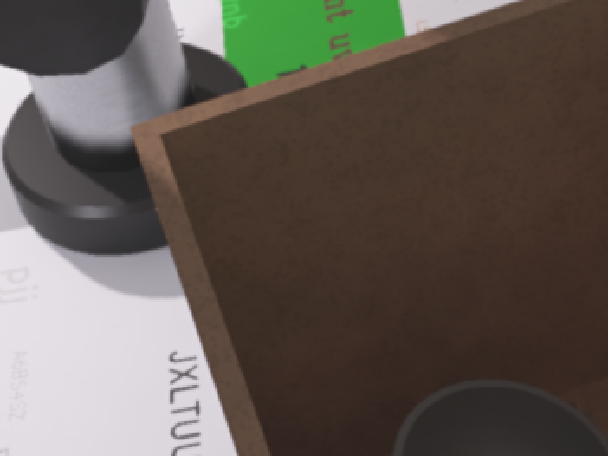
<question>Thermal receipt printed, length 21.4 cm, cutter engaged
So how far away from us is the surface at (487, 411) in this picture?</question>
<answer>68.4 cm.</answer>
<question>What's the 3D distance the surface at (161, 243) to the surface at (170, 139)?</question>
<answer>26.7 cm.</answer>
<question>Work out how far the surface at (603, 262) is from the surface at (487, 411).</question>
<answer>12.5 cm.</answer>
